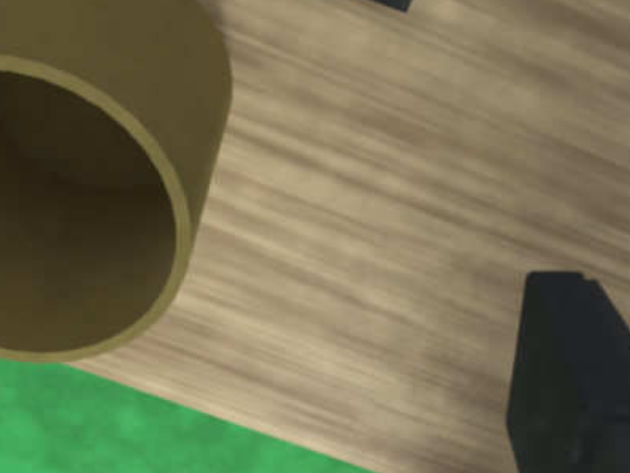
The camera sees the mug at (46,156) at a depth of 24 centimeters.
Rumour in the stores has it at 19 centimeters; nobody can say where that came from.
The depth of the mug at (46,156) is 24 centimeters.
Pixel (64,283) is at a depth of 21 centimeters.
